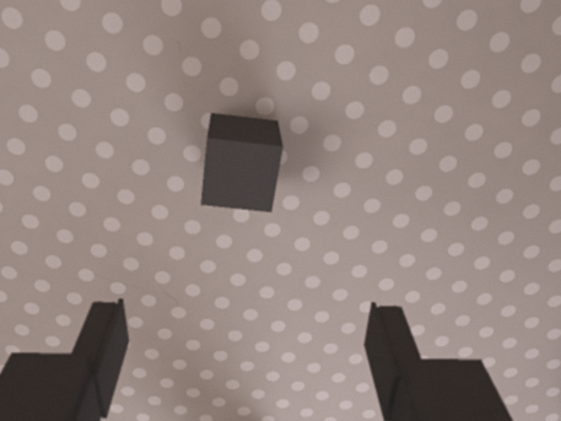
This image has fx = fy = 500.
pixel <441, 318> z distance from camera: 11.9 in
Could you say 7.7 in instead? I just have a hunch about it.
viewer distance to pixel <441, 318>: 11.9 in
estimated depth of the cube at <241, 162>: 8.2 in
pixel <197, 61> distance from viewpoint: 8.6 in
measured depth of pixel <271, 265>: 10.9 in
